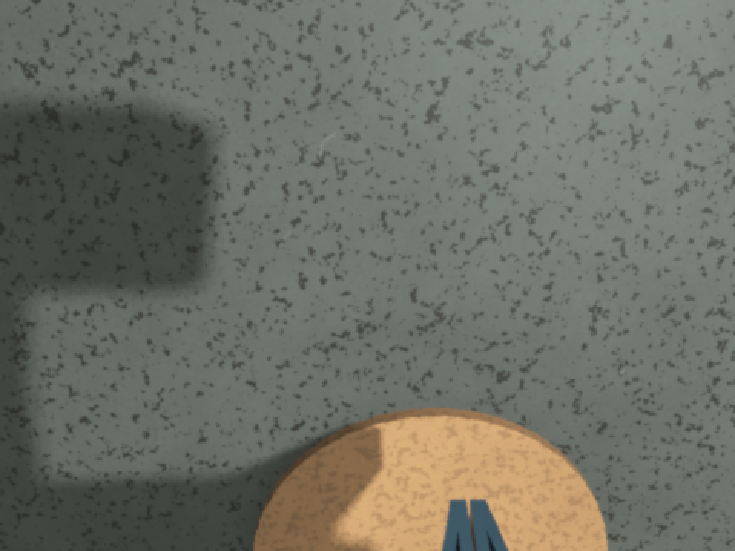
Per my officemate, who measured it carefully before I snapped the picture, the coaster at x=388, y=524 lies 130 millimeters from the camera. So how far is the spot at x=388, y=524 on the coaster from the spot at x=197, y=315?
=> Approx. 54 millimeters
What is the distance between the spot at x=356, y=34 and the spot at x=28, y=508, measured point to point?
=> Approx. 108 millimeters
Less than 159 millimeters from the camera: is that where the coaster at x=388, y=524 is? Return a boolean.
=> True
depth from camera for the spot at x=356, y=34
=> Approx. 102 millimeters
